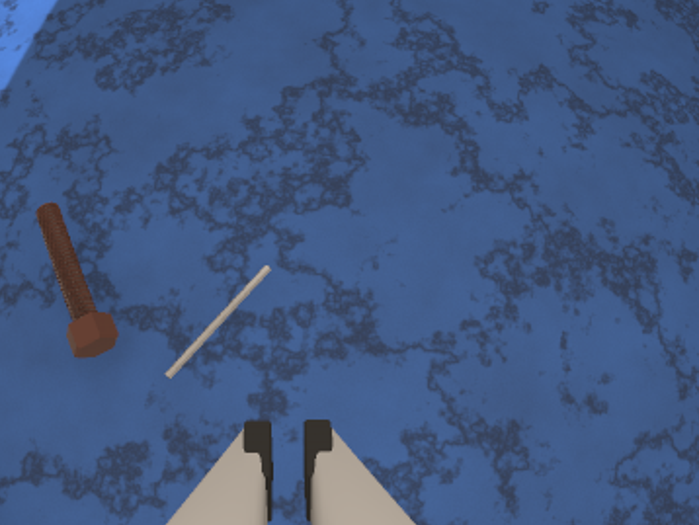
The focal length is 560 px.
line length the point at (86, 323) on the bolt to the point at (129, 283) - 3.1 cm
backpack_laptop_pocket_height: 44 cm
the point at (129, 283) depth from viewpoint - 22.7 cm
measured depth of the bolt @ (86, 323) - 20.1 cm
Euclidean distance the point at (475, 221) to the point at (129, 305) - 15.7 cm
